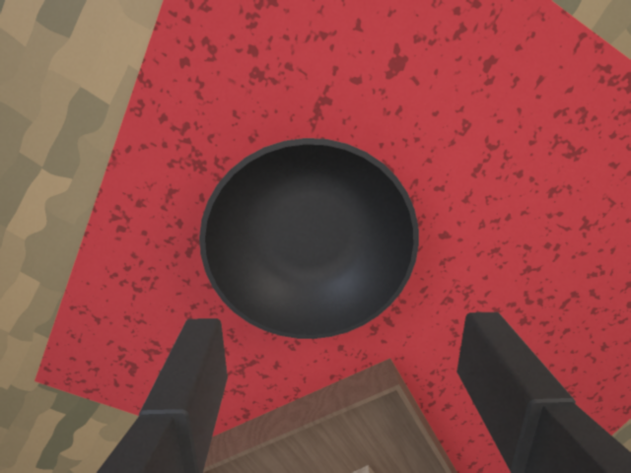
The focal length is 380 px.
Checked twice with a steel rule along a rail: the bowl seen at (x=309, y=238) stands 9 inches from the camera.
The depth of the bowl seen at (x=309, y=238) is 9 inches.
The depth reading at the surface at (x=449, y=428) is 11.8 inches.
